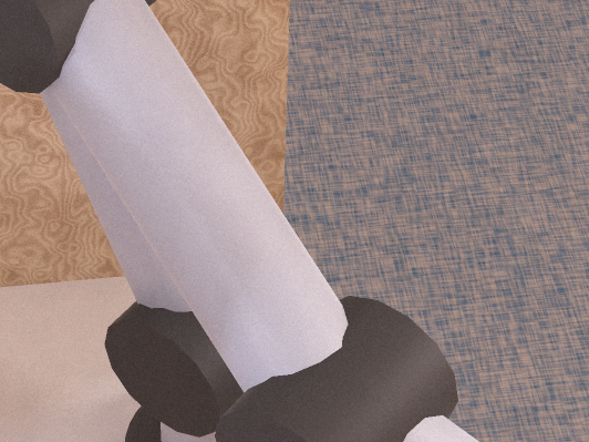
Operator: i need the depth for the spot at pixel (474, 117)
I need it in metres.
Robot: approx. 2.44 m
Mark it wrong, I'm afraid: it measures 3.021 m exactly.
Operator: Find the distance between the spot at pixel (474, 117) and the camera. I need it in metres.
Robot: 3.021 m
